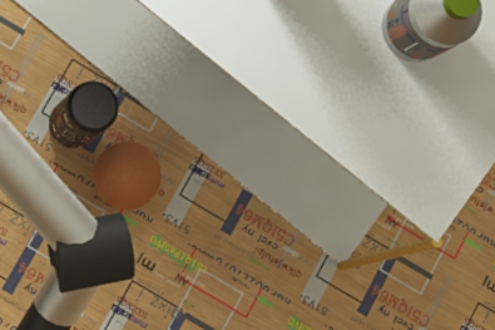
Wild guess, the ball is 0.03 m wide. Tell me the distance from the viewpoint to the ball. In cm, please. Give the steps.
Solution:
Real size ~ 7.0 cm
Endpoints: (94, 175), (161, 175)
Size in the image = 161 - 94 = 67 px
Focal length ~ 2050 px
Depth = focal length * real size / size in the image = 2050 * 7.0 / 67 = 214.2 cm
